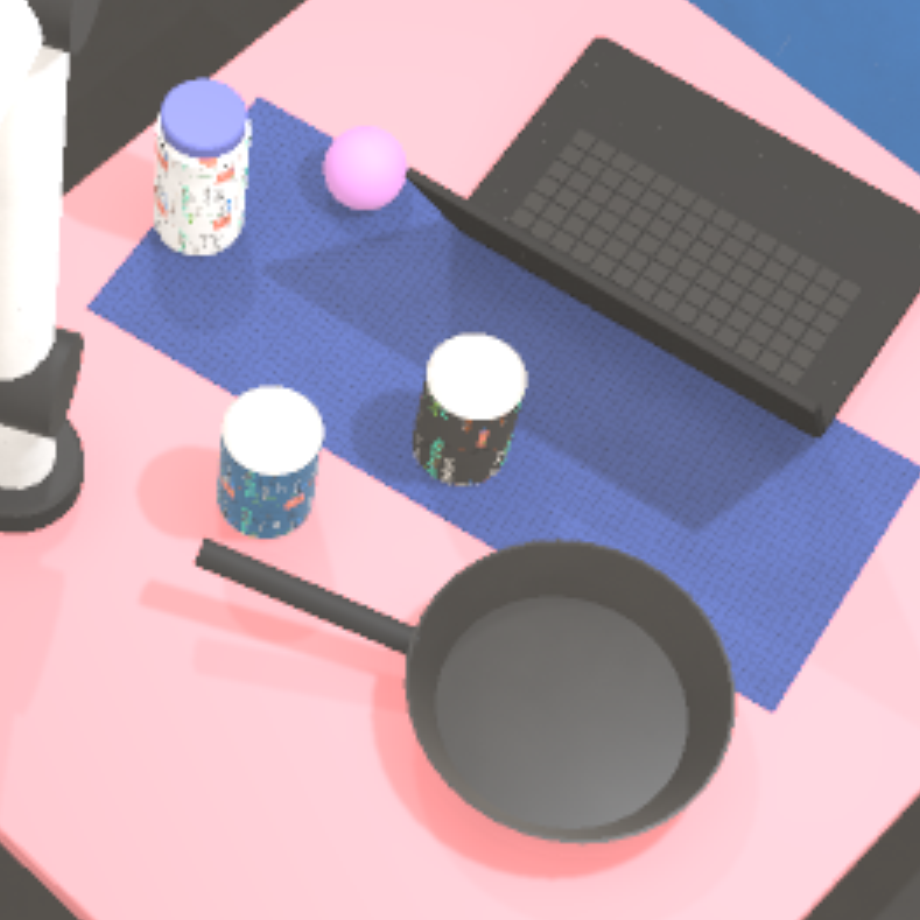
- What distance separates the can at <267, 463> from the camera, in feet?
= 6.3
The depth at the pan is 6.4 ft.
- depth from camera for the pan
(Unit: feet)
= 6.4
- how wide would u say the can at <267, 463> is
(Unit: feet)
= 0.2
